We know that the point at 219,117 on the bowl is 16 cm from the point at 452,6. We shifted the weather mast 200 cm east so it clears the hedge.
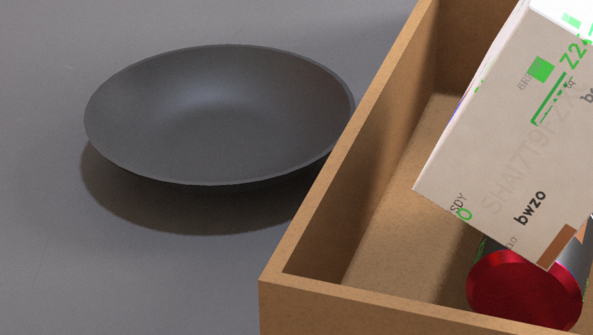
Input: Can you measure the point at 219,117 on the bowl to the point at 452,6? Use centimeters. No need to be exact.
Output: No need to estimate: it's 16 cm.
